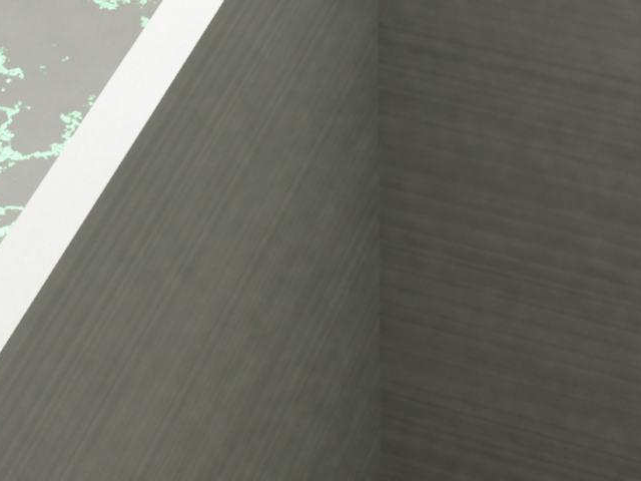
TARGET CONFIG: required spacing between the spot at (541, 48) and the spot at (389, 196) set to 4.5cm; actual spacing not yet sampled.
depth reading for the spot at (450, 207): 39.5cm
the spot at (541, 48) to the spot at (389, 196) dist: 5.7cm
